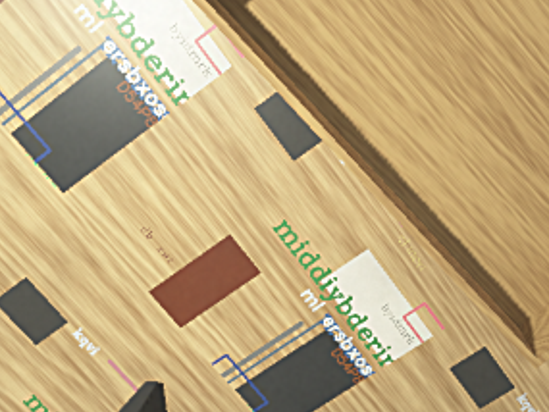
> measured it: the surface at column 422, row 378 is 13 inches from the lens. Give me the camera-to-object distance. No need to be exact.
13 inches
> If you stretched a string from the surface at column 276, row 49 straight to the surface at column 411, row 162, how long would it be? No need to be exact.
4 inches
